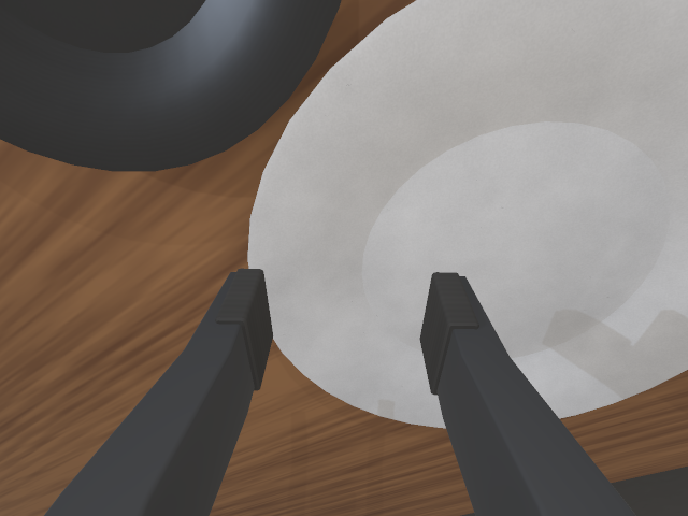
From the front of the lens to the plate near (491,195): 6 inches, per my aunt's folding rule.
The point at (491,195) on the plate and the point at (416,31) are 2.9 inches apart.
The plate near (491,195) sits 6 inches from the camera.
